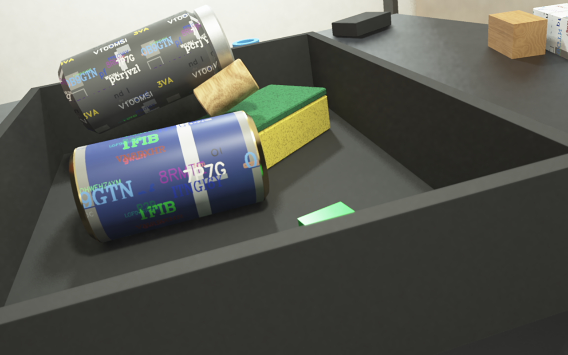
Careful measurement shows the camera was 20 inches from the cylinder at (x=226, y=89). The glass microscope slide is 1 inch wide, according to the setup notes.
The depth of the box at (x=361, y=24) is 43 inches.
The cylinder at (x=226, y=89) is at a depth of 20 inches.
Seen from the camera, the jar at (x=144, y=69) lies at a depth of 19.6 inches.
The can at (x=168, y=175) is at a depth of 15.7 inches.
